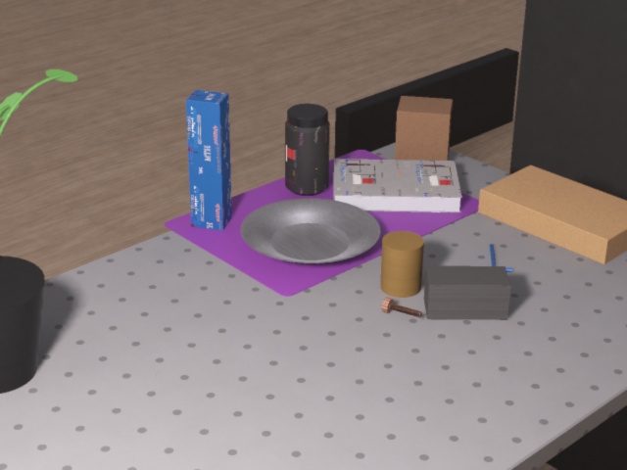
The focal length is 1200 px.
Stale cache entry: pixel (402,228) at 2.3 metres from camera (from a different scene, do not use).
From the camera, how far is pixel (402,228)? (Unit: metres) 1.7 metres
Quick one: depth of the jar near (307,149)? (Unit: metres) 1.7 metres
